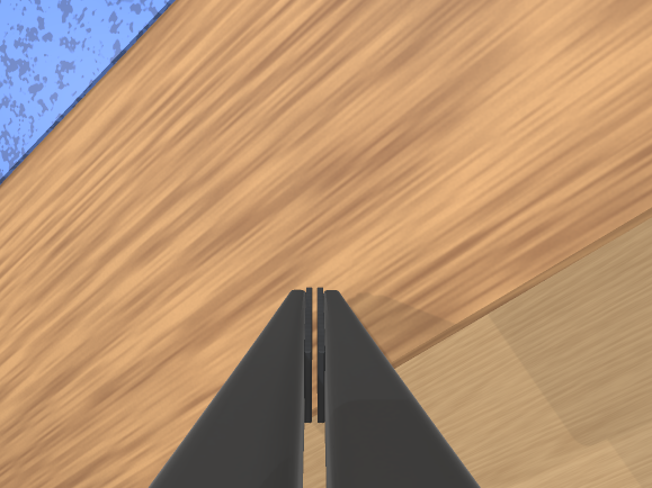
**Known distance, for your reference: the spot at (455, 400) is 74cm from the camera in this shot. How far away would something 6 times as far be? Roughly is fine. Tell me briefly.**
Going by the figure you gave, it's 444cm.

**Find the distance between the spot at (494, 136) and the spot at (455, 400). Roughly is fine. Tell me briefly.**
The direct distance between the spot at (494, 136) and the spot at (455, 400) works out to 72cm.

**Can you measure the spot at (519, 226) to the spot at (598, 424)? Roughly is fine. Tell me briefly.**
The Euclidean distance from the spot at (519, 226) to the spot at (598, 424) measures 73cm.

